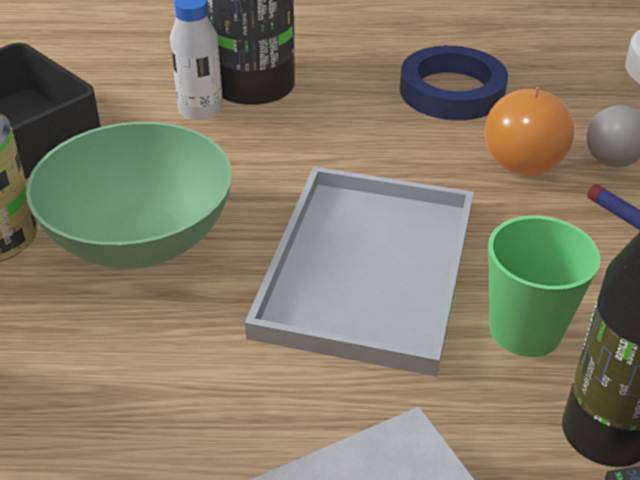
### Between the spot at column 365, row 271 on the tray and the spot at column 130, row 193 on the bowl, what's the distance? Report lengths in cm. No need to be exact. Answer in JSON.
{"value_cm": 22}

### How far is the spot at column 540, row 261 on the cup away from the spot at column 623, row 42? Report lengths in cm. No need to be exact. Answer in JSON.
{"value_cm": 46}

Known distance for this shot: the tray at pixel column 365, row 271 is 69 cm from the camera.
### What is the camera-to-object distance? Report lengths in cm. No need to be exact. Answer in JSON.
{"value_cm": 69}

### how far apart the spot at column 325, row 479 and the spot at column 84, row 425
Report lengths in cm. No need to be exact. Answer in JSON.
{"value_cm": 17}

